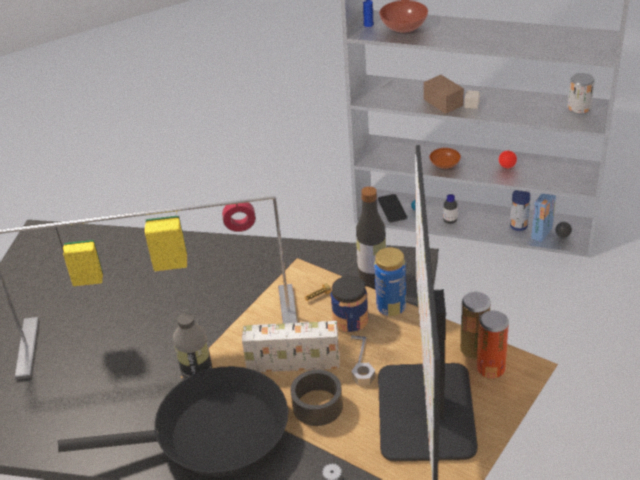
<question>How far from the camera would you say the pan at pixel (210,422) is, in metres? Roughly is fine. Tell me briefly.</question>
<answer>1.8 m or so.</answer>
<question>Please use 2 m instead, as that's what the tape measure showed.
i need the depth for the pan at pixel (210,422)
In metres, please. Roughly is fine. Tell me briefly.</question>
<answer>2 m from the camera.</answer>
